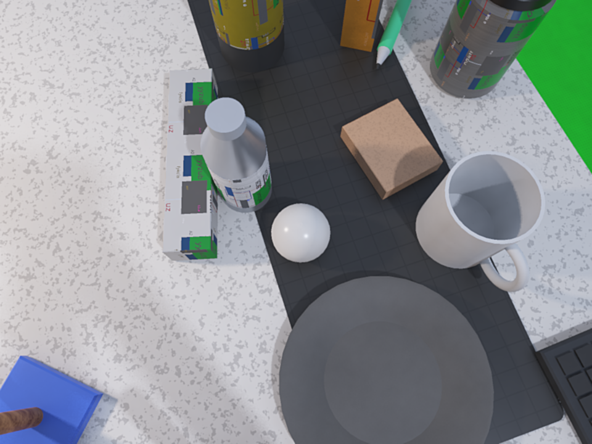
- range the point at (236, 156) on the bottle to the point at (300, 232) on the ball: 3.7 inches
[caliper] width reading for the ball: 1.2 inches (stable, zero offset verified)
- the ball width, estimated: 1.2 inches
